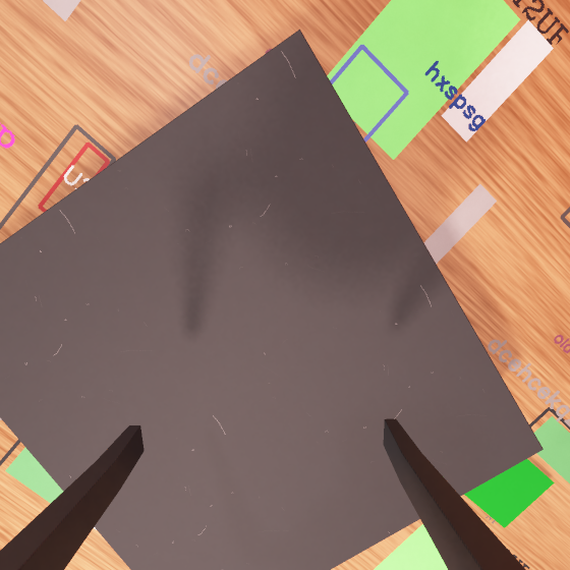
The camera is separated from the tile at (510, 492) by 226 mm.
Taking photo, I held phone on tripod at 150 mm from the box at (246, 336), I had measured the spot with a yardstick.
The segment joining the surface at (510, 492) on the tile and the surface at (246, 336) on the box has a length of 235 mm.
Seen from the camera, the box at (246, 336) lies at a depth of 150 mm.
